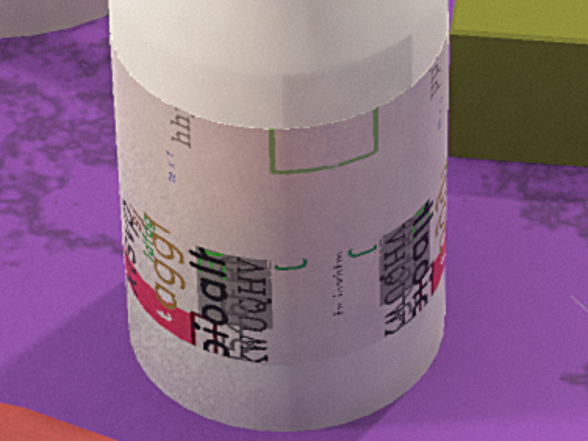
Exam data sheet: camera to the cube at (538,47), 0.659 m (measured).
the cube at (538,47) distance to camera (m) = 0.659
